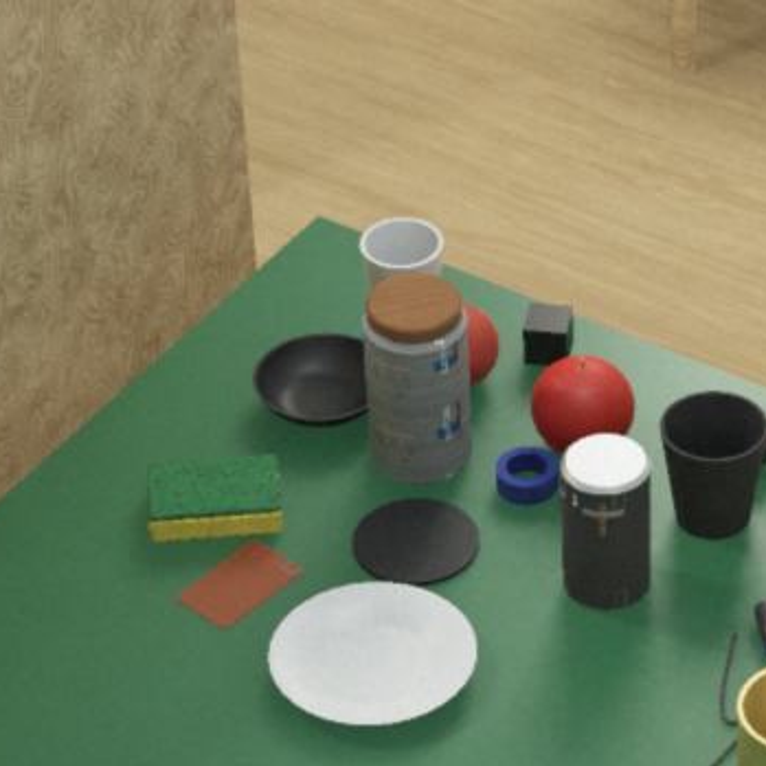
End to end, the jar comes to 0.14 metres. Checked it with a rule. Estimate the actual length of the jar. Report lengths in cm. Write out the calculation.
Actual span ≈ 14.0 cm (given)
No estimate is needed, so the answer is 14.0 cm.
